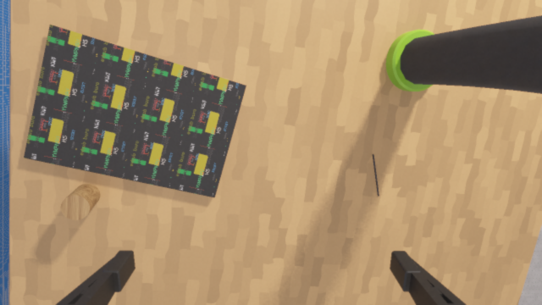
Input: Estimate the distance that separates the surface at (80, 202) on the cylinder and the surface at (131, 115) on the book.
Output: roughly 12 centimeters
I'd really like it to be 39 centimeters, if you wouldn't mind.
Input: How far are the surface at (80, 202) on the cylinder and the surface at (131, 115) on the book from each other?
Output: roughly 12 centimeters
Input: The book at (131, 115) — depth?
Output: roughly 43 centimeters
